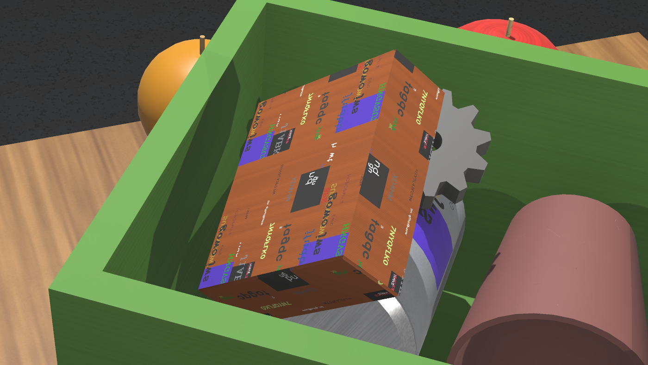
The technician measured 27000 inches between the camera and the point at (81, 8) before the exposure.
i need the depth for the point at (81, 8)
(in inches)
Roughly 87.8 inches. The 27000 inches figure must have the wrong number or unit.

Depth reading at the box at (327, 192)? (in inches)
around 14.5 inches

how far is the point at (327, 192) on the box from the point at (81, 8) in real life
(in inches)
around 77 inches

